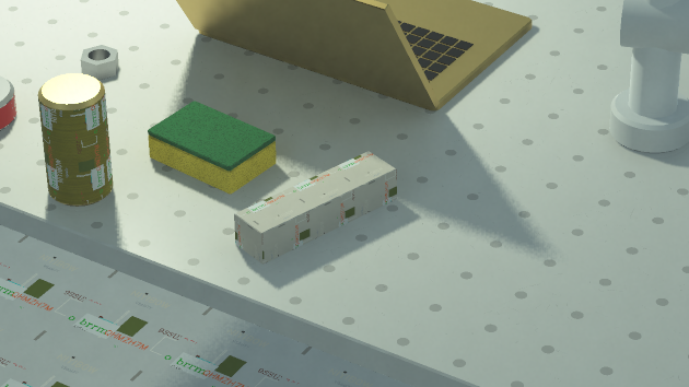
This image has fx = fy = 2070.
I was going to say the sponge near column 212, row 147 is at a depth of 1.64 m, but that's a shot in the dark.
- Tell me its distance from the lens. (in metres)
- 2.11 m or so.
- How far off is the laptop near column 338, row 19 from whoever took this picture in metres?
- Close to 2.13 m.
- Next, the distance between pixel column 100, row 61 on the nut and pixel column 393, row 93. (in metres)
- I get 0.33 m.
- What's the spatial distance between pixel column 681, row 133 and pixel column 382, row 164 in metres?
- Just about 0.32 m.
